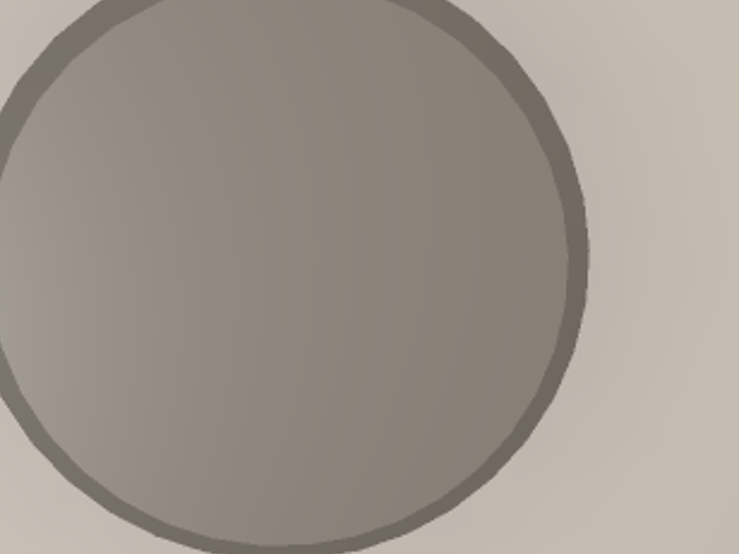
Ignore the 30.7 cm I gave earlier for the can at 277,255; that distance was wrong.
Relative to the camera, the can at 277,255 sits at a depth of 15.6 cm.
